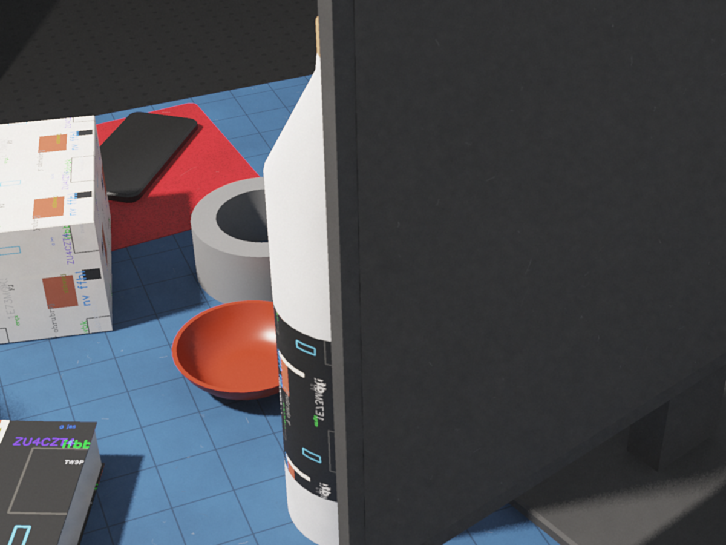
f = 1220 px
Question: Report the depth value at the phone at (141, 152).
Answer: About 108.5 cm from the camera.

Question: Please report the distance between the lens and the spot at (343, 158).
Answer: It's 44.1 cm away.

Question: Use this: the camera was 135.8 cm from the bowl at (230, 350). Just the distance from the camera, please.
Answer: 135.8 cm from the camera.

